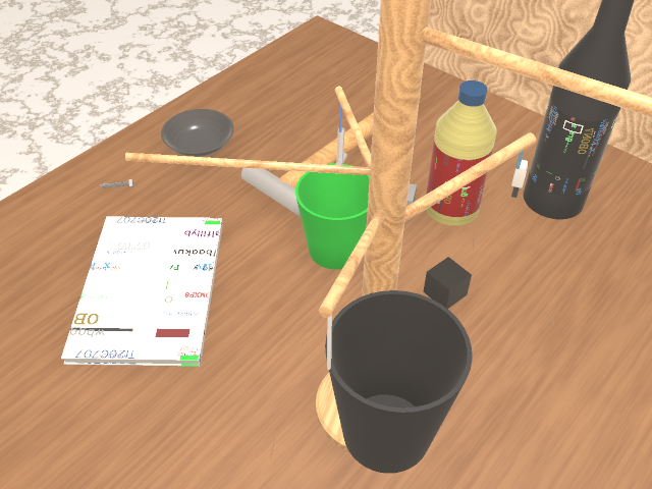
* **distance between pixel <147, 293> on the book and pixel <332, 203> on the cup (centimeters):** 23.5
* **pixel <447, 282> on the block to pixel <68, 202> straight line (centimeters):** 48.4
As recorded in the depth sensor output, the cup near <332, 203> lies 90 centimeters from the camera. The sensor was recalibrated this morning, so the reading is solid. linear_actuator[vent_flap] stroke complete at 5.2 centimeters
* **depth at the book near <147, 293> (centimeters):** 84.2
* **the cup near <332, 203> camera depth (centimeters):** 90
